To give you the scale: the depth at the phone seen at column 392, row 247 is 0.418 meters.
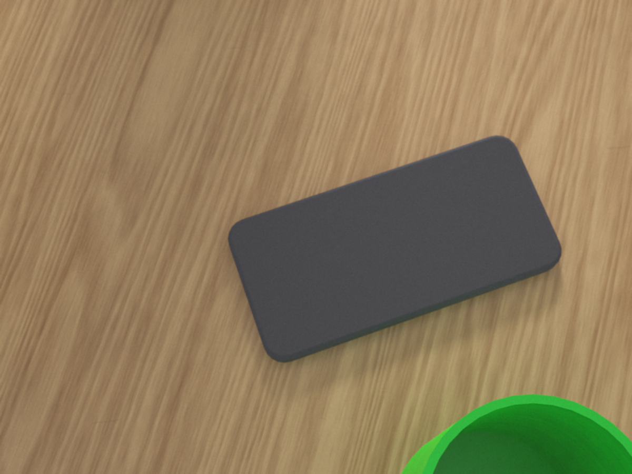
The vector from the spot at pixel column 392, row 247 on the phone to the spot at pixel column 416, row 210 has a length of 0.021 meters.
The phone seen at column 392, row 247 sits 0.418 meters from the camera.
